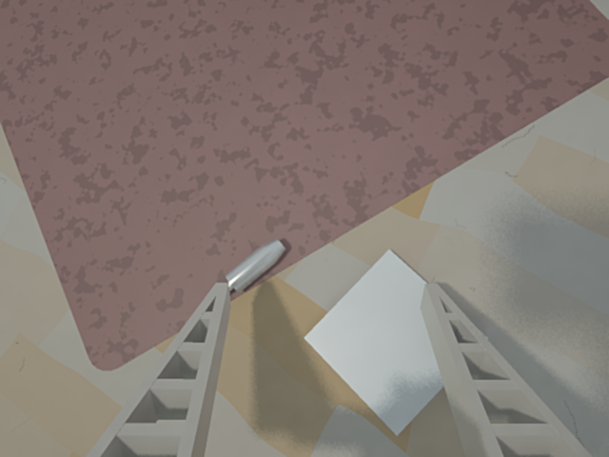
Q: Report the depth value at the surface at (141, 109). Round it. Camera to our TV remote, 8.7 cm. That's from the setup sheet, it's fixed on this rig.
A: 21 cm
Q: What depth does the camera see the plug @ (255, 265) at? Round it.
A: 18 cm
